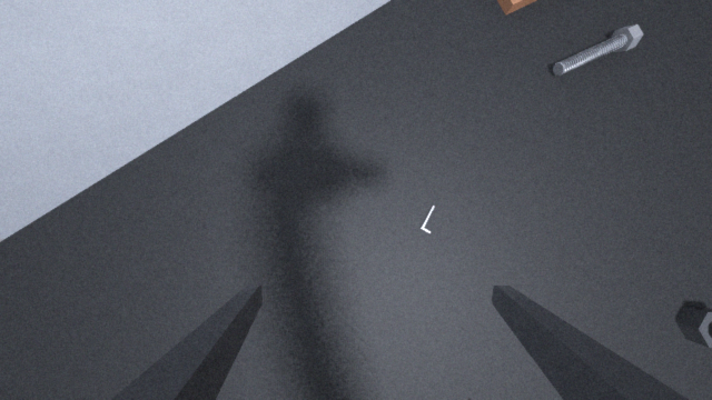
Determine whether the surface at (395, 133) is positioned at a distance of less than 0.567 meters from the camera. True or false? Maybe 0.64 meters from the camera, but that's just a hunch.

True.

